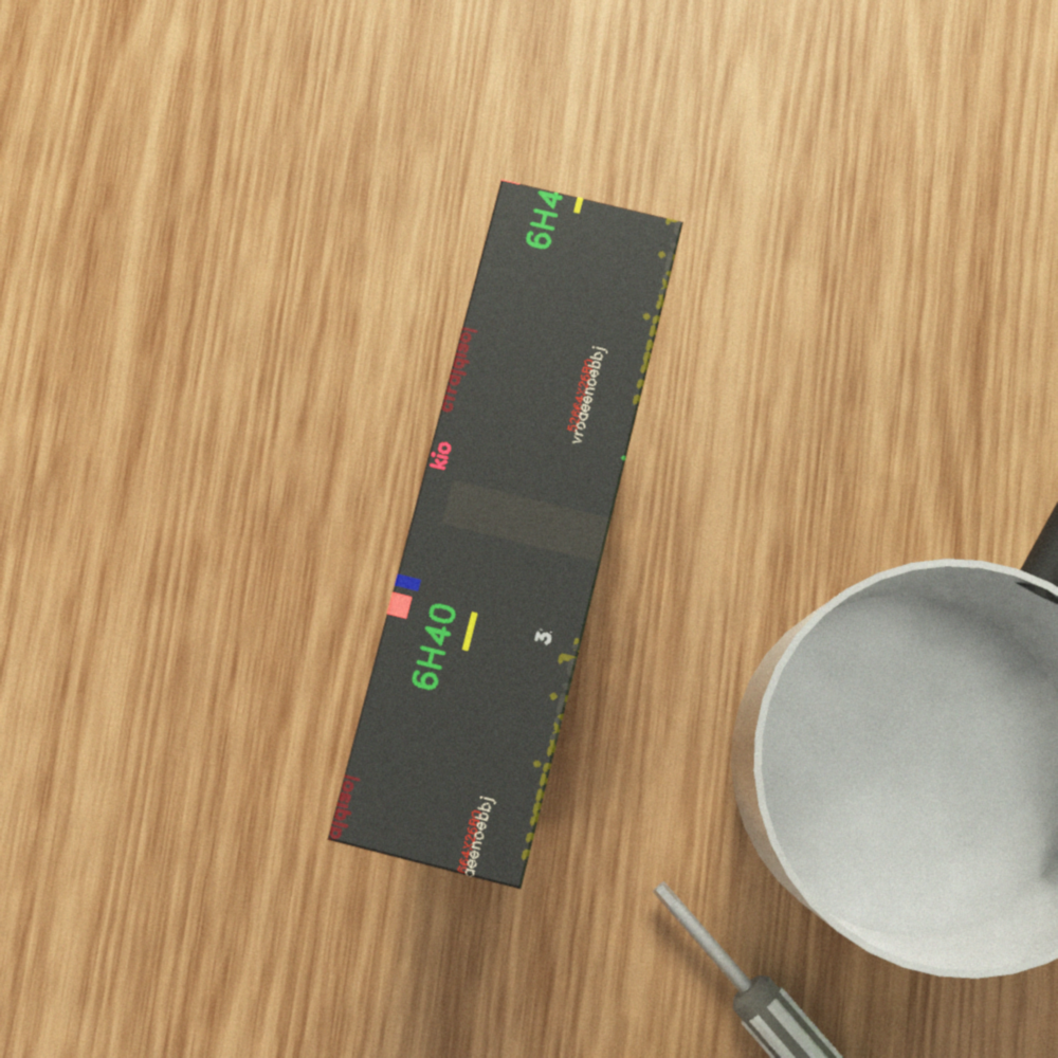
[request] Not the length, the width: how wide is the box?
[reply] 53mm
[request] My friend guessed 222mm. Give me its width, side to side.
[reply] 53mm
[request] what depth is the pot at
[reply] 700mm
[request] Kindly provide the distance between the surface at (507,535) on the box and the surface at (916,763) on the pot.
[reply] 359mm
